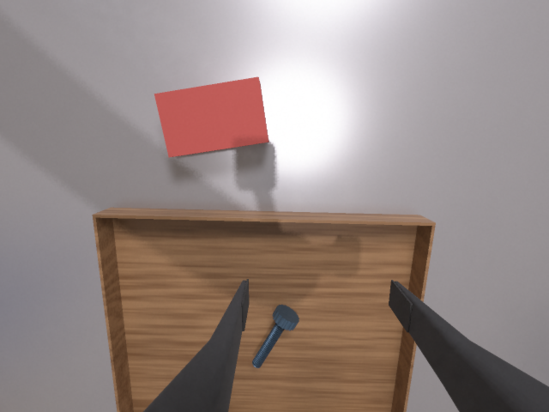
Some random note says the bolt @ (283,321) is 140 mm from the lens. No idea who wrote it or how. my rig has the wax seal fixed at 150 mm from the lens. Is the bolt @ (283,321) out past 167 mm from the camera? Yes.
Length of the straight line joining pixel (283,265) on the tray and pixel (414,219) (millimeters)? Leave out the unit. 121
